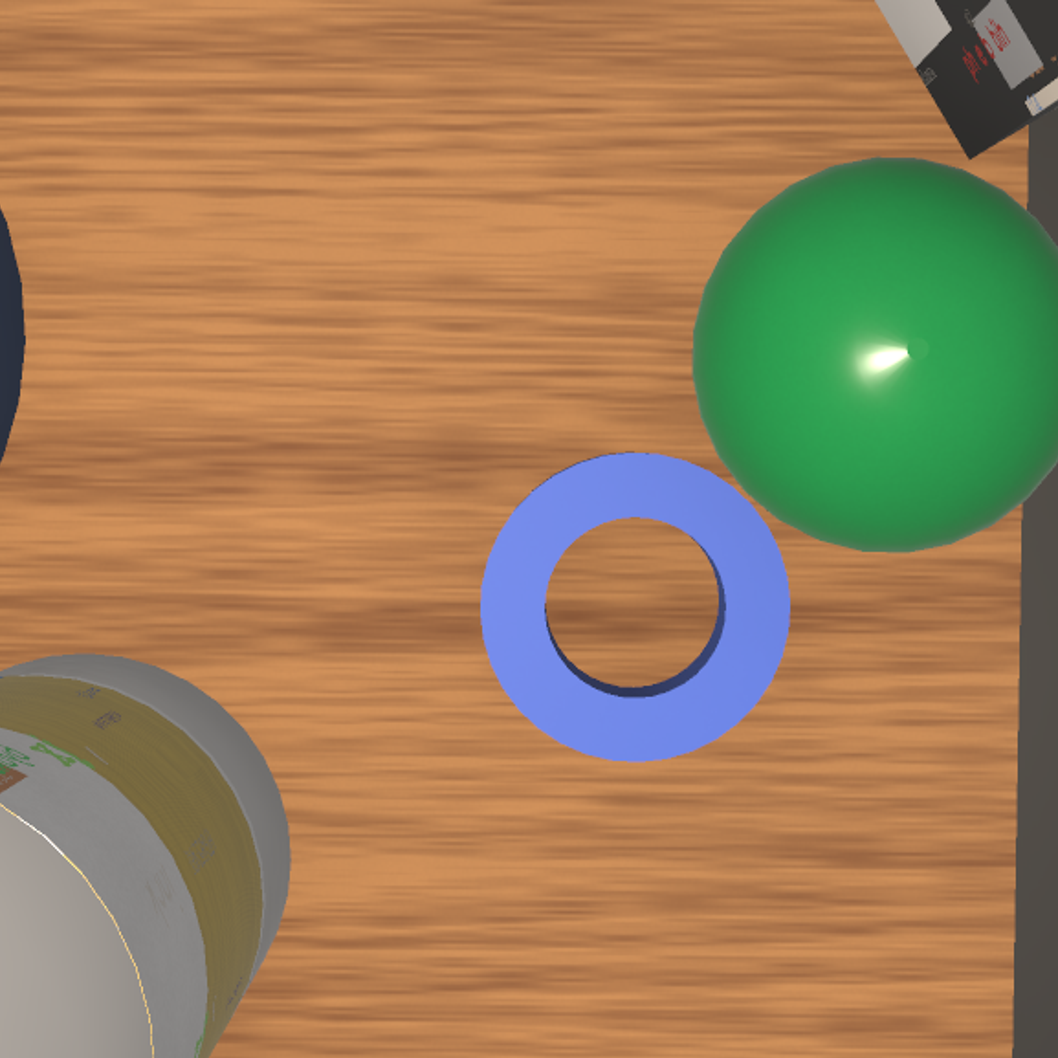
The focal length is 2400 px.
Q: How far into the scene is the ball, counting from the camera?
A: 15 inches
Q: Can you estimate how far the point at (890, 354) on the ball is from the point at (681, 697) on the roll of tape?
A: 3 inches
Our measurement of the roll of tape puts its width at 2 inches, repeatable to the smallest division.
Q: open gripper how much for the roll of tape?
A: 2 inches
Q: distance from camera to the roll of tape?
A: 16 inches
